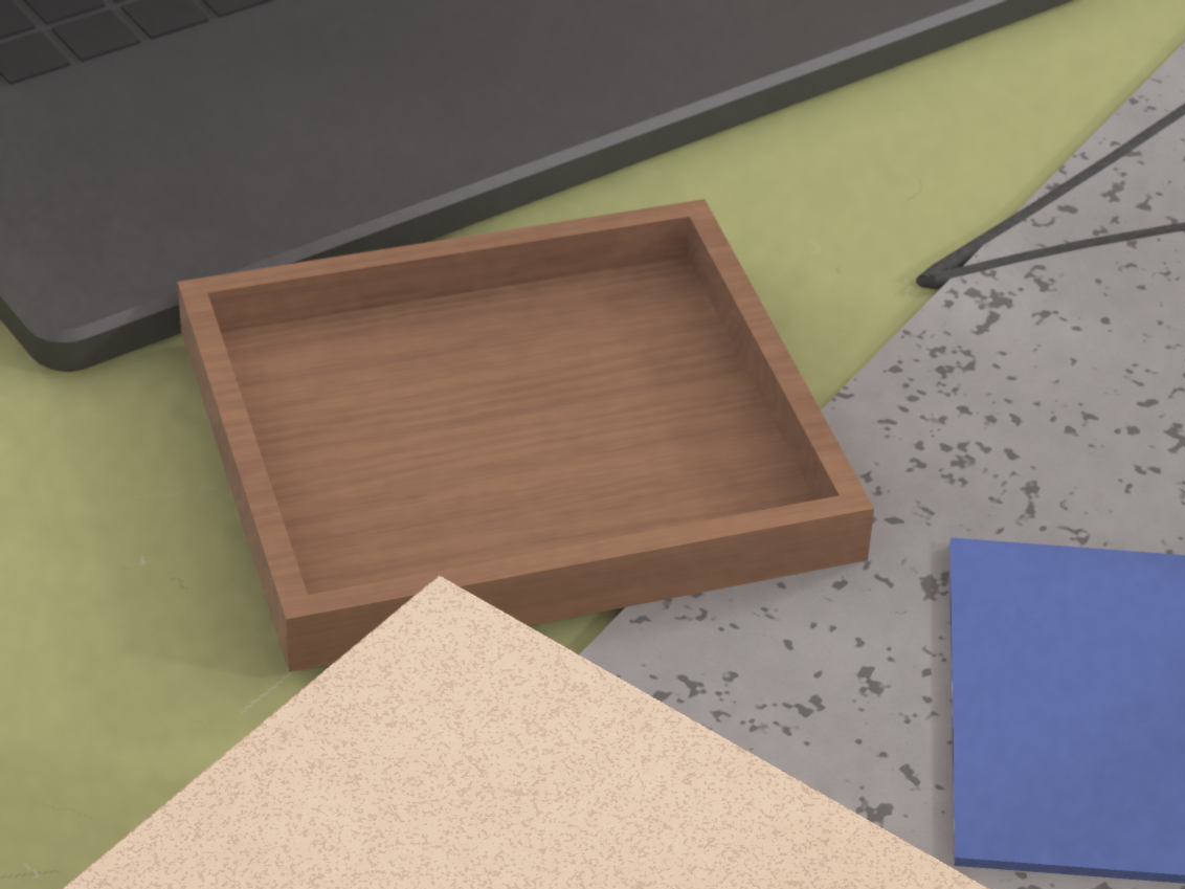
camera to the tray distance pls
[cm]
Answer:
64.6 centimeters
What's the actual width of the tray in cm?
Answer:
12.4 centimeters
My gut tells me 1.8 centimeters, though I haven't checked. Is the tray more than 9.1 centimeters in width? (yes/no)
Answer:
yes
